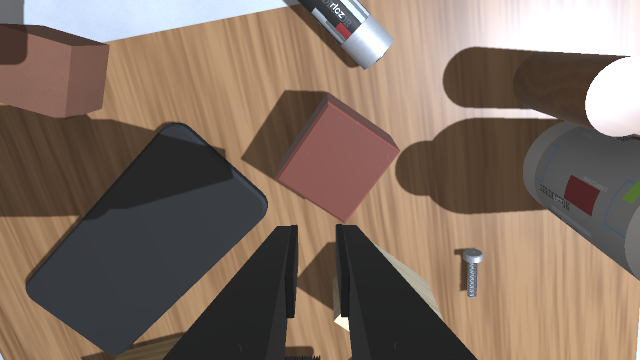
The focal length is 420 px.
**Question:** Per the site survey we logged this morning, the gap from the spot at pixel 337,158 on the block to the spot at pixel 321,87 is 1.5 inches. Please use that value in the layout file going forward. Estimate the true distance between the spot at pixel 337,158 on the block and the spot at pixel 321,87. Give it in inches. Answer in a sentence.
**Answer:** Taking depth into account, the spot at pixel 337,158 on the block and the spot at pixel 321,87 are 1.5 inches apart.

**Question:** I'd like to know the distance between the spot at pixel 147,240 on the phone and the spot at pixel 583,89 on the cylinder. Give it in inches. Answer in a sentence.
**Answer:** In the real scene, the spot at pixel 147,240 on the phone and the spot at pixel 583,89 on the cylinder are separated by 7.1 inches, point to point.

